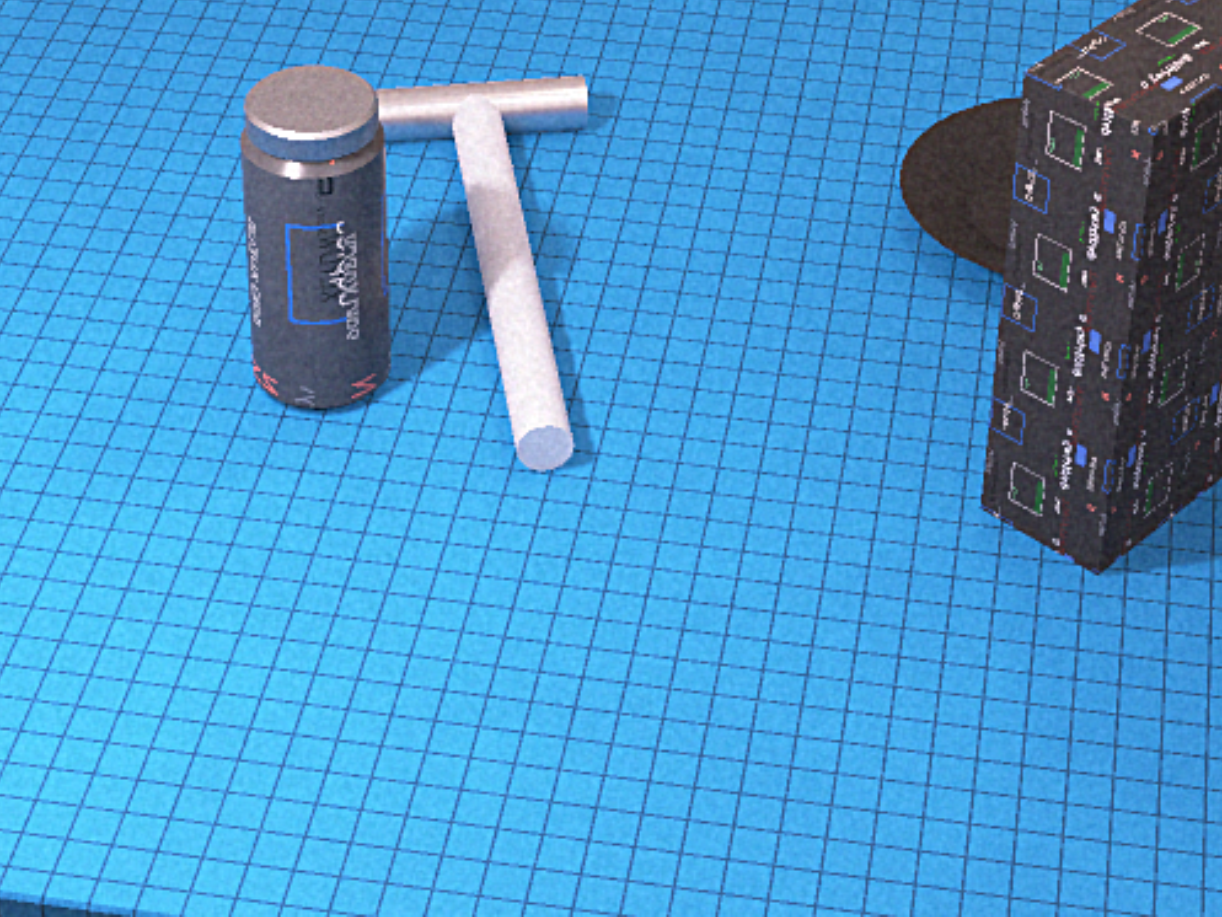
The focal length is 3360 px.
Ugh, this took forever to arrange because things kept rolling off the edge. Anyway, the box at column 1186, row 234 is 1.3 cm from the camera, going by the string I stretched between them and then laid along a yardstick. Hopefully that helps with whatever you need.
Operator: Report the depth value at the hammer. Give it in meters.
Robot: approximately 1.55 meters
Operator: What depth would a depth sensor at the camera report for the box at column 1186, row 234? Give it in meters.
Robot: That 1.3 cm doesn't fit this picture. I'd estimate 1.32 meters.
